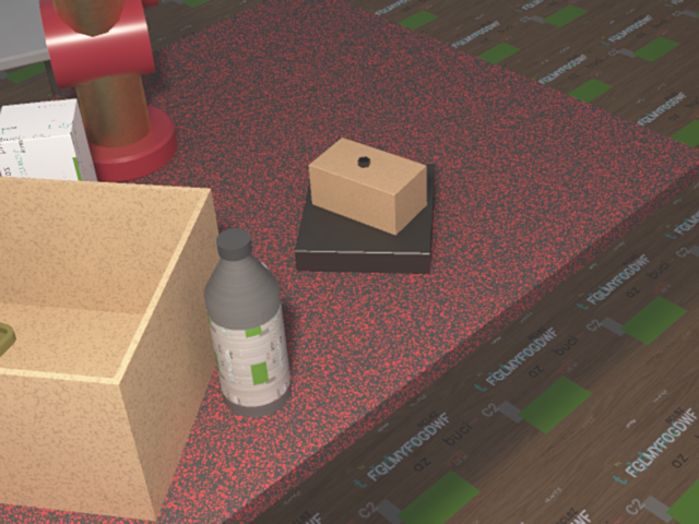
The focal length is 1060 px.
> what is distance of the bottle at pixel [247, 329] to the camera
93.4cm.
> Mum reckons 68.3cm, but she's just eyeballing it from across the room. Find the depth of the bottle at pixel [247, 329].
93.4cm.
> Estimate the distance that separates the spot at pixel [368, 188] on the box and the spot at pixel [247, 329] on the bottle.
27.7cm.
